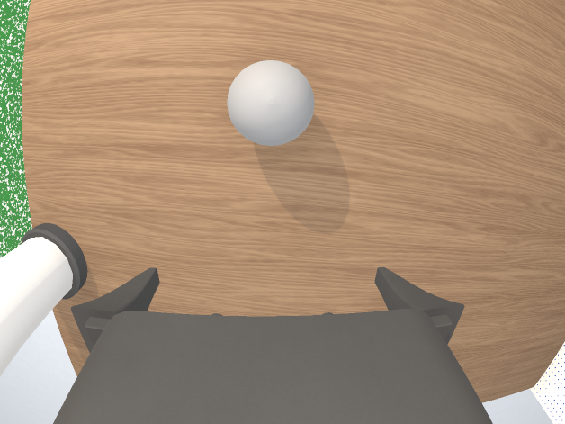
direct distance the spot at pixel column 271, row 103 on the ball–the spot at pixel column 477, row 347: 0.428 meters
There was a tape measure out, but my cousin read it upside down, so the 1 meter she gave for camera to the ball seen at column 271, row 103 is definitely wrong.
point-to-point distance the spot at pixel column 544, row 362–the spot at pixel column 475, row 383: 0.2 meters
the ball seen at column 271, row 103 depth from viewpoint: 0.18 meters
